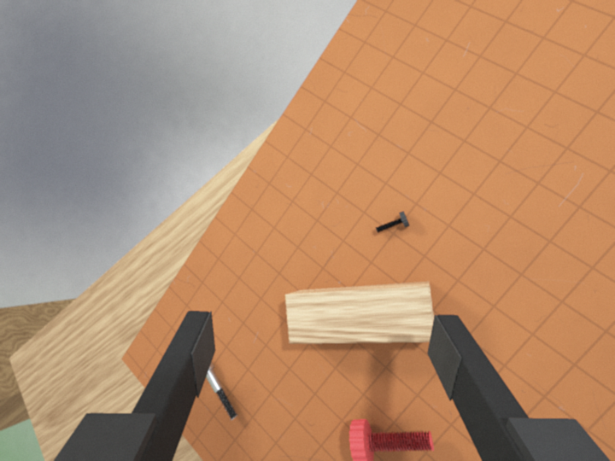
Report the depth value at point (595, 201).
It's 21.4 cm away.
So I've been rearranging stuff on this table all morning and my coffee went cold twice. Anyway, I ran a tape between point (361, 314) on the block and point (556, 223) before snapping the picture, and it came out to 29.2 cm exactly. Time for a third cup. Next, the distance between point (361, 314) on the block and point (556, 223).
I get 29.2 cm.
